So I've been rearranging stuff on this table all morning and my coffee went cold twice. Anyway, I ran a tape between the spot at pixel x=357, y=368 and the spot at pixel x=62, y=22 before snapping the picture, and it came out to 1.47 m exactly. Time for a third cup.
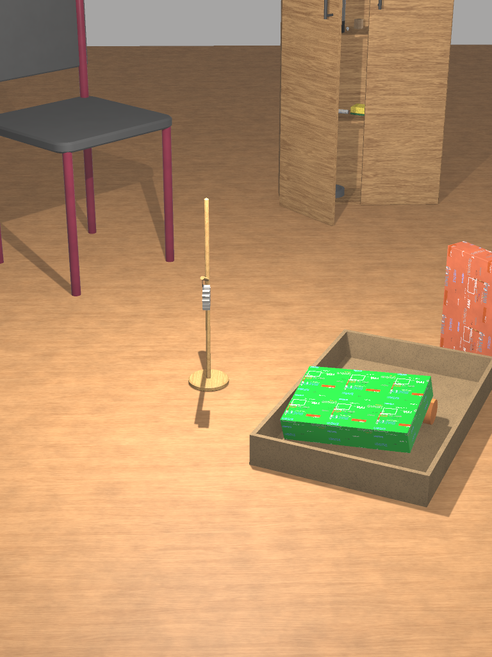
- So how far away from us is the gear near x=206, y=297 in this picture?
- 2.52 m
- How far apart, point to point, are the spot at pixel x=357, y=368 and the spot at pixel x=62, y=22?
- 1.47 m
